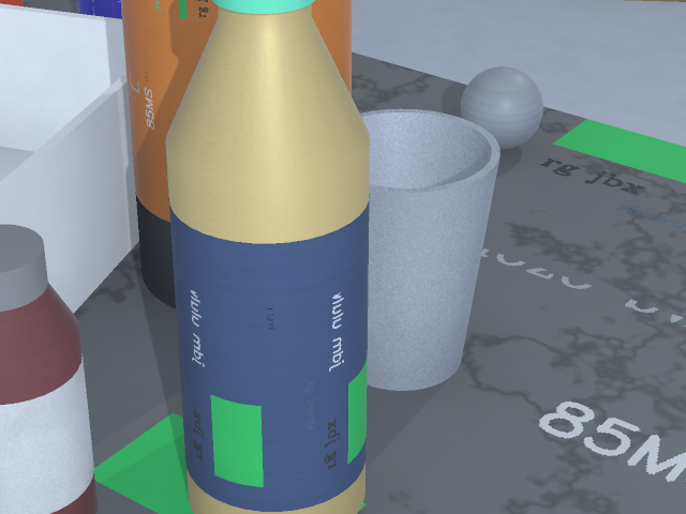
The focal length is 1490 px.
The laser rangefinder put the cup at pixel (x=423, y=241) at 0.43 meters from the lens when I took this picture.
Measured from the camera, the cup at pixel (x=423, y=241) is 0.43 meters away.
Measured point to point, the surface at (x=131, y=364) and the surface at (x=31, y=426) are 0.099 meters apart.
